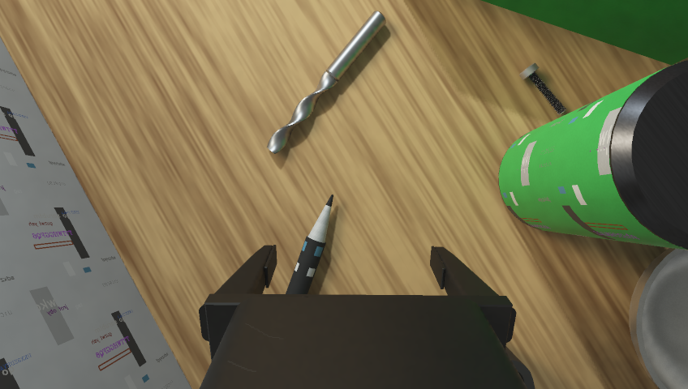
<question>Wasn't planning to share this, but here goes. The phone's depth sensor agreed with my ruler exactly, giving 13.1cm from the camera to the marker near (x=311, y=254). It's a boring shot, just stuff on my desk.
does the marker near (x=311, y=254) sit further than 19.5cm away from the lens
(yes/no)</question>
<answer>No</answer>
